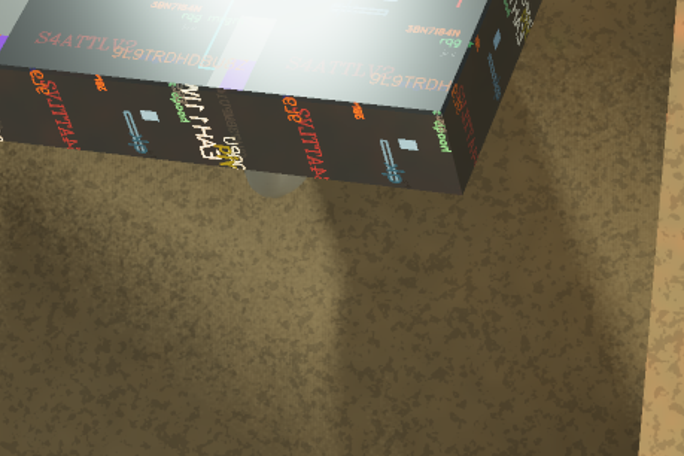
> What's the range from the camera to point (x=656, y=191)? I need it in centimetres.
82.8 cm
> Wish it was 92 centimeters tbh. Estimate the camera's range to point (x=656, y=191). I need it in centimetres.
82.8 cm
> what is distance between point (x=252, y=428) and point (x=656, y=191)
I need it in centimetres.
14 cm
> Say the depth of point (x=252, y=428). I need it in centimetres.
81.3 cm
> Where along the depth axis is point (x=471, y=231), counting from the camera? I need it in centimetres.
82.9 cm
